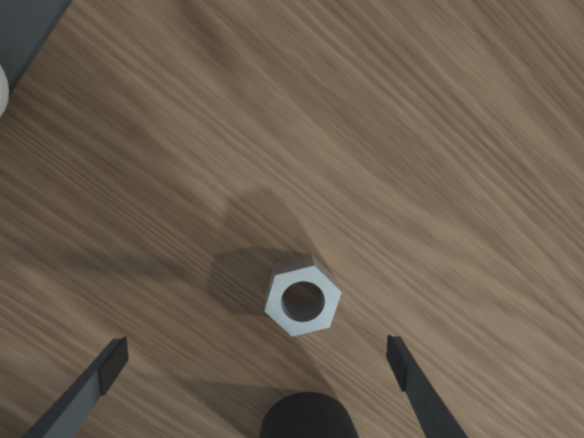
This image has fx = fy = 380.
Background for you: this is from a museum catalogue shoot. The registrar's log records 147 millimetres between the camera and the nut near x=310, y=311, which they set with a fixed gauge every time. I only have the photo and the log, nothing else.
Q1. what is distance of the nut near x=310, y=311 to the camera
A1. 147 millimetres

